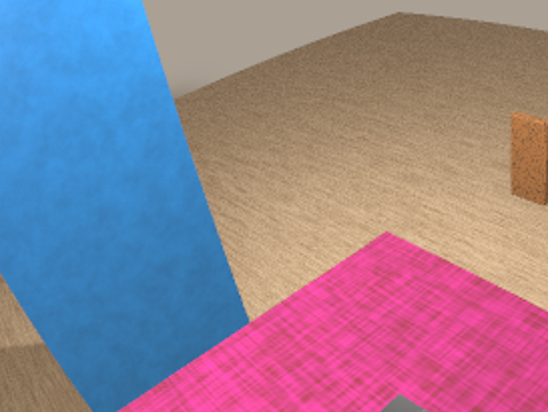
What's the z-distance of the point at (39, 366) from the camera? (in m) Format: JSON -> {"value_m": 2.125}
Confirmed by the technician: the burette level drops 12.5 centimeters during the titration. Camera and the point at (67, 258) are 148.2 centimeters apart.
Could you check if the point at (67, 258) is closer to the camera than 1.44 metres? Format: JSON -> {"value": false}
